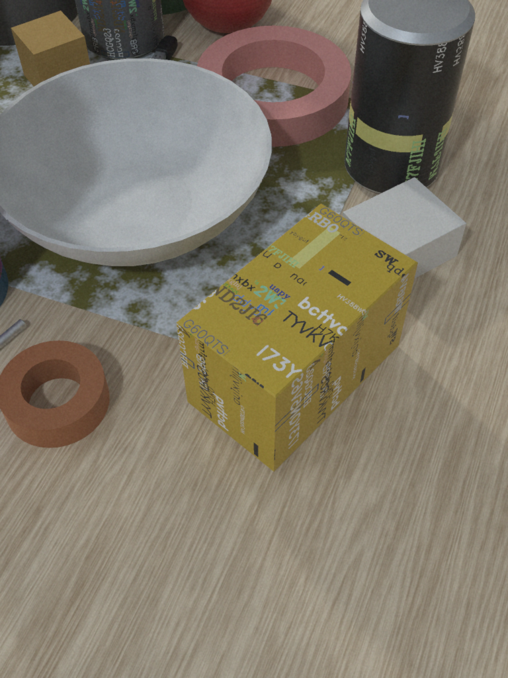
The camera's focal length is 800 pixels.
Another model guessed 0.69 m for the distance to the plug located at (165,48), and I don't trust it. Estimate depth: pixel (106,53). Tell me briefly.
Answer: 0.626 m.
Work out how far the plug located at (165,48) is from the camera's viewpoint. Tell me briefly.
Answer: About 0.623 m from the camera.
